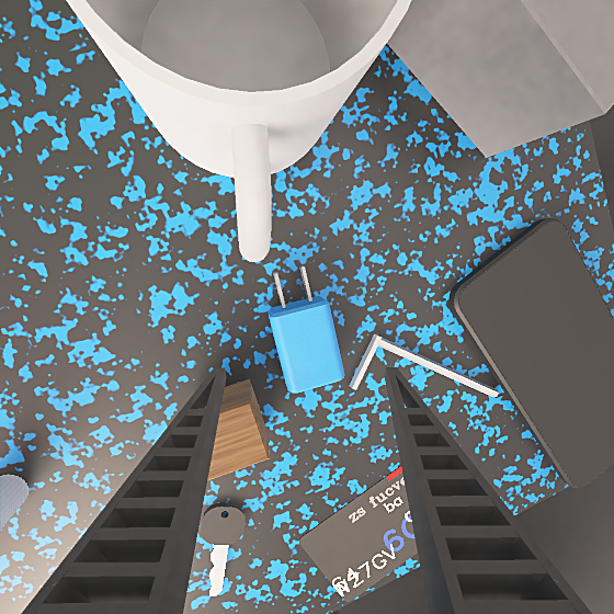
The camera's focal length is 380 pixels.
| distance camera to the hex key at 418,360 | 198 millimetres |
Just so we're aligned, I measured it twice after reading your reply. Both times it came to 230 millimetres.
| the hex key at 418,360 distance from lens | 230 millimetres |
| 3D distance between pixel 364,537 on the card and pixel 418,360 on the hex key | 124 millimetres |
